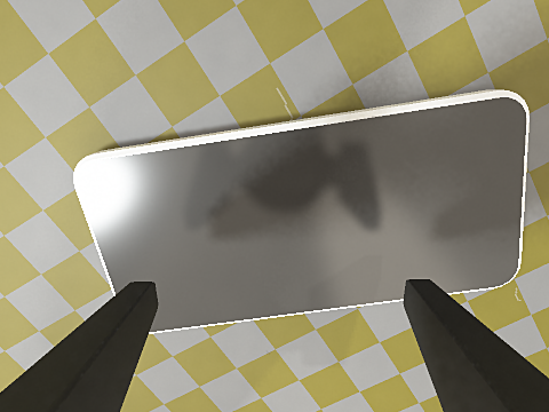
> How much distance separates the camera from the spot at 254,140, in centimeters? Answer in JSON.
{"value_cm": 11.1}
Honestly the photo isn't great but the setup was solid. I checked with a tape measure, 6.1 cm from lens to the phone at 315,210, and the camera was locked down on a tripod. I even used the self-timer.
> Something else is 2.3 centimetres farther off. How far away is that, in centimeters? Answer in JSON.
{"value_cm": 8.4}
